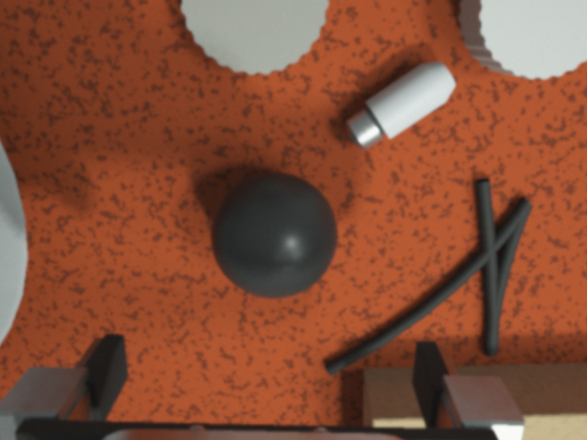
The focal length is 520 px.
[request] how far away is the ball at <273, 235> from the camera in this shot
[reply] 203 mm from the camera.
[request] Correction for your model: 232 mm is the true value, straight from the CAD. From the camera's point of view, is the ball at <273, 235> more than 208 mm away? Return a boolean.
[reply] true
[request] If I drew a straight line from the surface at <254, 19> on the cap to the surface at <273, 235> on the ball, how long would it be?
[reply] Straight line: 103 mm.
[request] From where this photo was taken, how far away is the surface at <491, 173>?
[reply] The depth is 284 mm.
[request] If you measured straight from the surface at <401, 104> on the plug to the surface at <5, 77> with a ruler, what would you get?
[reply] It comes to 204 mm.
